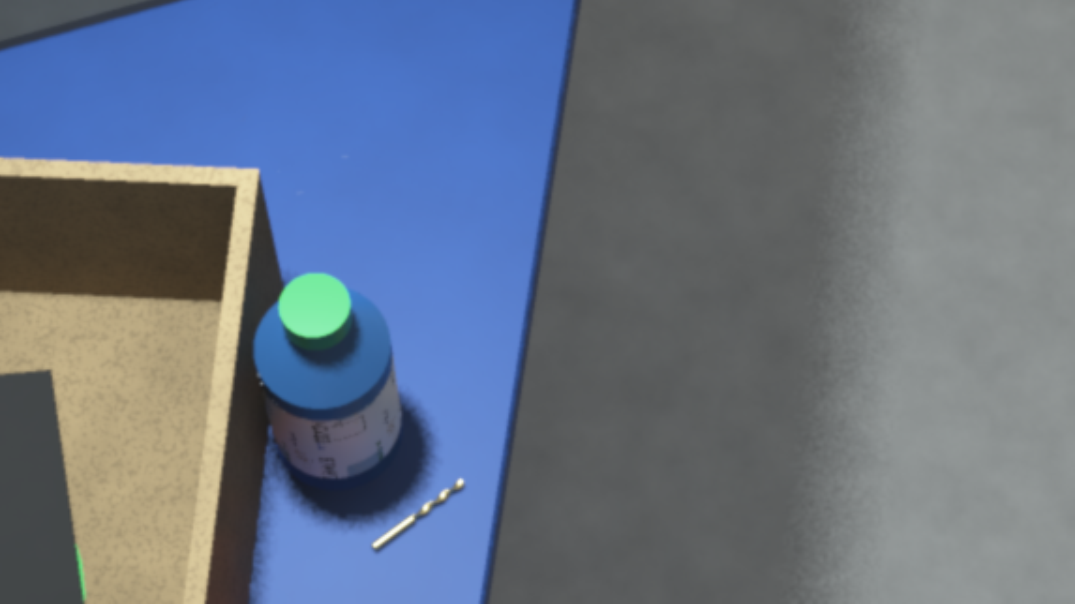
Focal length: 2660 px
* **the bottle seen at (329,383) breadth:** 2.3 in
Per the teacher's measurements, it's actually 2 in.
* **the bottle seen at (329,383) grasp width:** 2 in
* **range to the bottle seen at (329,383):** 39.6 in
